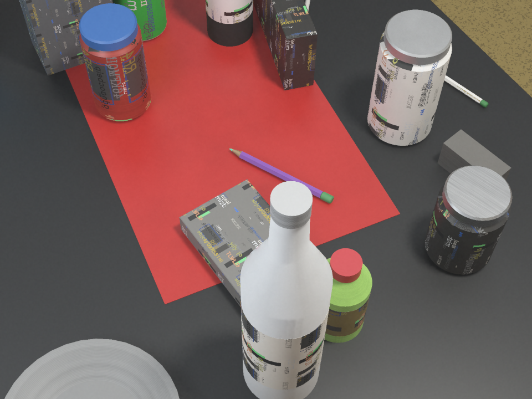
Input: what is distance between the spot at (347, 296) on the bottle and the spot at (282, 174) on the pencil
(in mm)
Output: ~221 mm
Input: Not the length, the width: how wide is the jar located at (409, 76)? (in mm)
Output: ~75 mm
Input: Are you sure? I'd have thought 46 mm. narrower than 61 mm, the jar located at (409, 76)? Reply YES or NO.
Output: NO
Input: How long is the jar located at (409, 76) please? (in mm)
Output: ~161 mm
